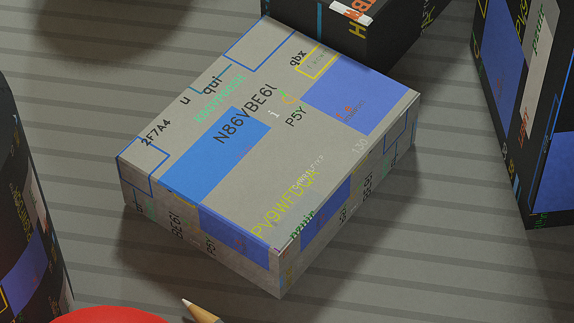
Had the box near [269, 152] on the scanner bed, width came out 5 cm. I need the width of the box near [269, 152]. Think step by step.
Real size: about 5.0 cm (given)
Answer: 5.0 cm
